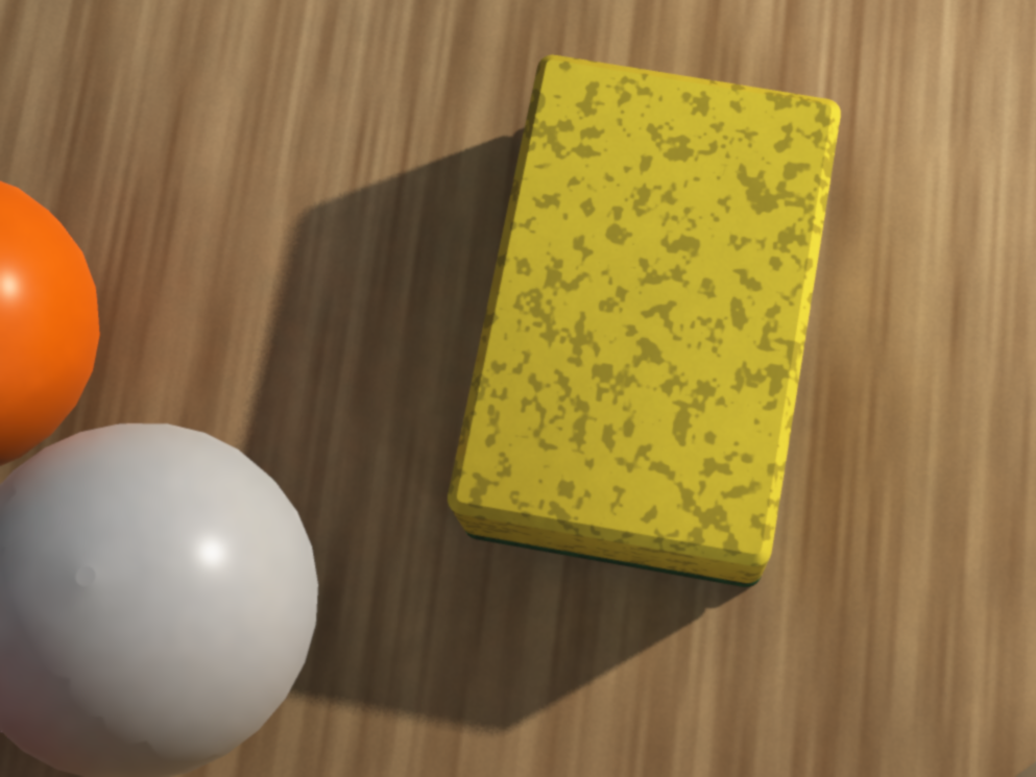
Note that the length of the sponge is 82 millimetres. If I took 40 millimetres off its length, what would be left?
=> 42 millimetres
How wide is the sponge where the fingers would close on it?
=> 51 millimetres
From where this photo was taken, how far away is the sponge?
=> 293 millimetres
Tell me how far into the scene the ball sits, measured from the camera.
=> 257 millimetres
